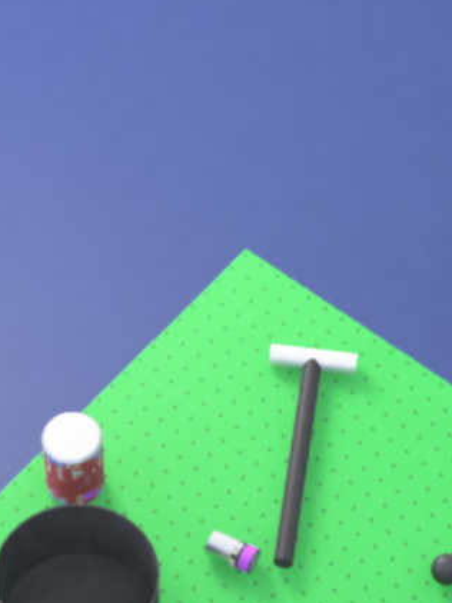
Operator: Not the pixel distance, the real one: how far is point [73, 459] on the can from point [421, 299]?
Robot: I'd say 1.36 meters.
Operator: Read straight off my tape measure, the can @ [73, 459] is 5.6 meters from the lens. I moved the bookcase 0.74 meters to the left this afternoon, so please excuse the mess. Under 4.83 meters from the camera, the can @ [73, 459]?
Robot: no
